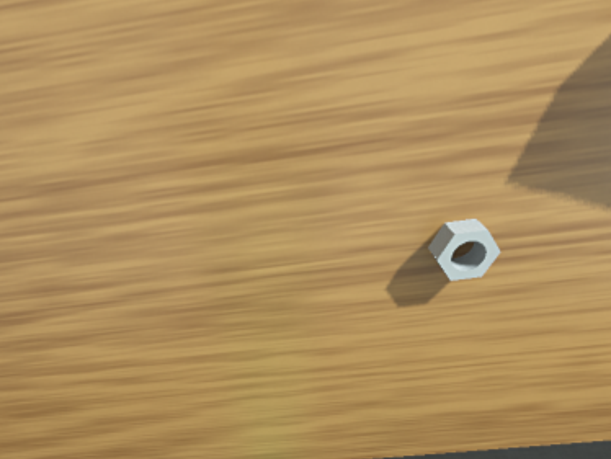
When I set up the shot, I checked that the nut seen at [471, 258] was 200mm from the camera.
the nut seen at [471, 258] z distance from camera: 200mm
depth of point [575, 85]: 181mm
